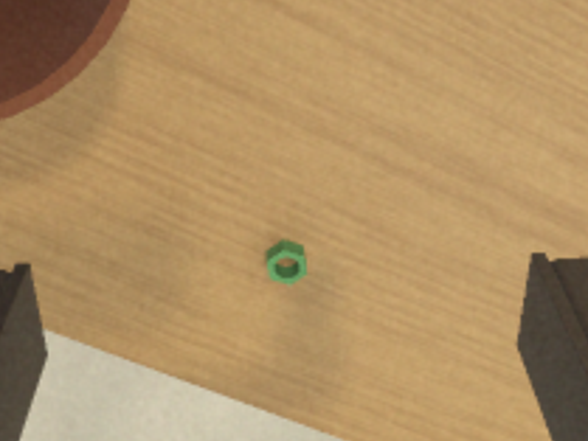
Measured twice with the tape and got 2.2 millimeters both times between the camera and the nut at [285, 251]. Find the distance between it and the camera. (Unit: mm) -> 2.2 millimeters can't be right. It looks like about 276 millimeters.
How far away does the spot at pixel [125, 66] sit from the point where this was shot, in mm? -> 245 millimeters
